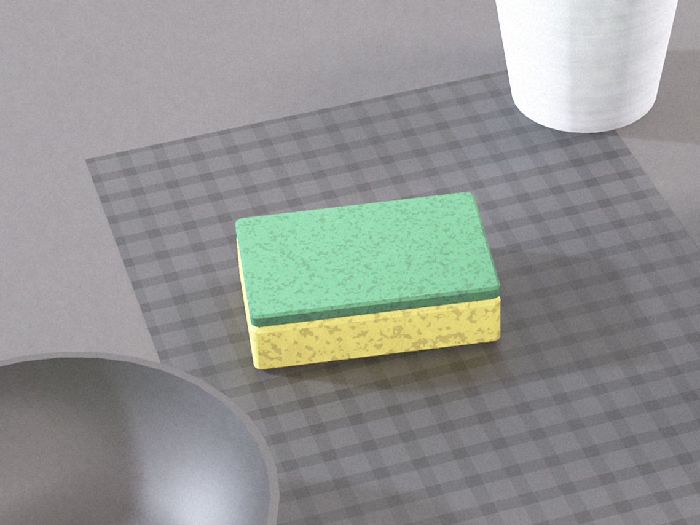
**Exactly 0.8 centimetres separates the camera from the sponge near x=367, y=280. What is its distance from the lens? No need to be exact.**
Roughly 84 centimetres. The 0.8 centimetres figure must have the wrong number or unit.

